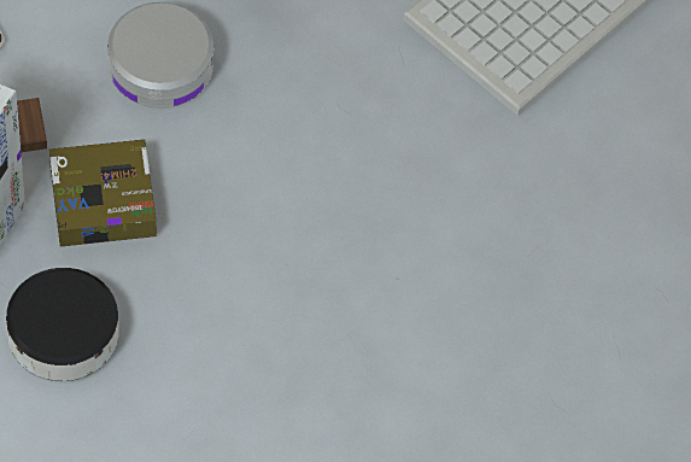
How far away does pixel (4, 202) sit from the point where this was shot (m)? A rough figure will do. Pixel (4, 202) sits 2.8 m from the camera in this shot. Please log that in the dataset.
2.8 m
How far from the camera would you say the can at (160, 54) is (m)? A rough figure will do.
approximately 2.9 m
